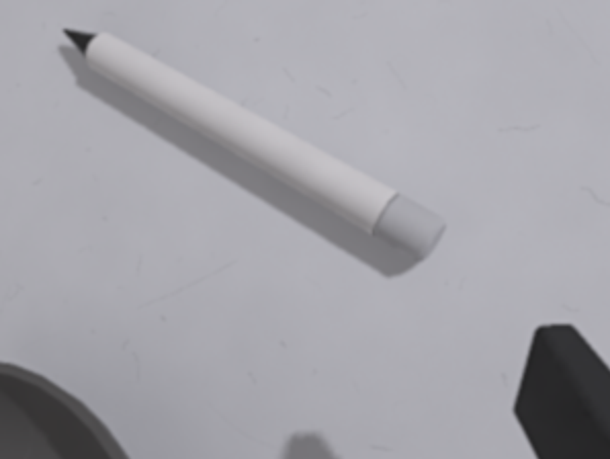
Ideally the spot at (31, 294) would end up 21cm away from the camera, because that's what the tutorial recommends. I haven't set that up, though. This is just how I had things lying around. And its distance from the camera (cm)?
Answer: 21.2cm
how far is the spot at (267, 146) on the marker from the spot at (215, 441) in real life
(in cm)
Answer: 8.7cm
